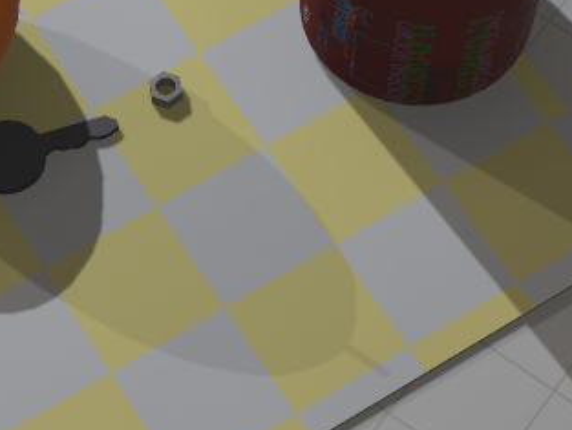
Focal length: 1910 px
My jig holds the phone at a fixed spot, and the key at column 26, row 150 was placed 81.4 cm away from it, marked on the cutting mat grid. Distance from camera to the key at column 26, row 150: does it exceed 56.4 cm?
yep
